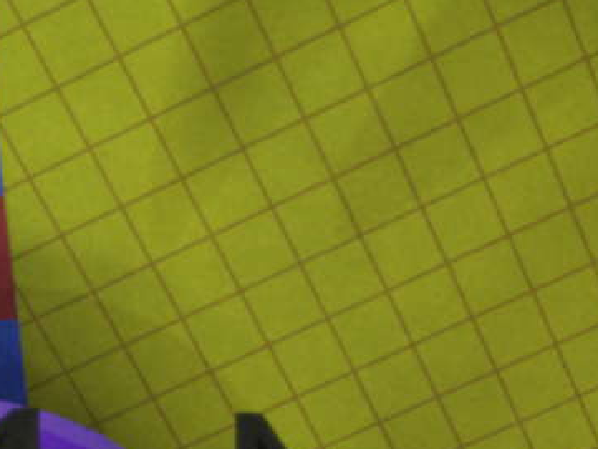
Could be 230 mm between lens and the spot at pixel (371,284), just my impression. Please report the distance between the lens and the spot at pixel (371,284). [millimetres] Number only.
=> 167
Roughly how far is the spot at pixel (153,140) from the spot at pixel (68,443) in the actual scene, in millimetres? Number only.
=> 49
